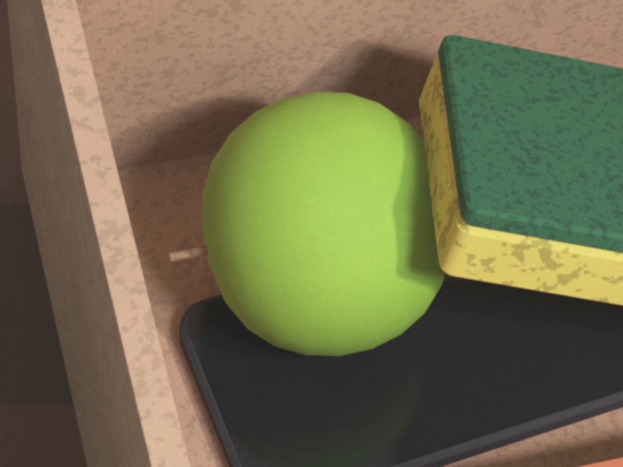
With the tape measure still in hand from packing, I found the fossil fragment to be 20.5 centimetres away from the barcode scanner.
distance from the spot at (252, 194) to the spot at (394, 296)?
About 4.6 centimetres, straight-line.
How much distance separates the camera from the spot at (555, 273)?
About 58.4 centimetres.
